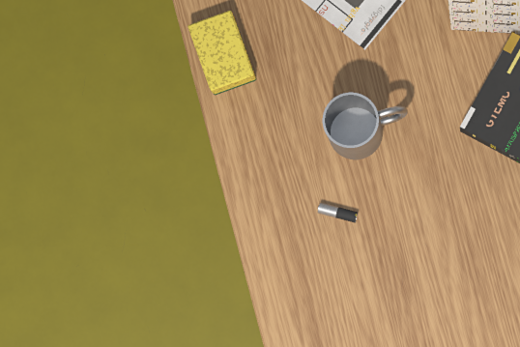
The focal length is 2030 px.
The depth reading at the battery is 2.58 metres.
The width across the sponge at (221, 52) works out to 0.06 metres.
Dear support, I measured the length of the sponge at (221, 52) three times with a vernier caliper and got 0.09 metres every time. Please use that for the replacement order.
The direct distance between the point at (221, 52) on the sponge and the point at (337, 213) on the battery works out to 0.24 metres.
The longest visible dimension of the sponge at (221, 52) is 0.09 metres.
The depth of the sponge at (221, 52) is 2.41 metres.
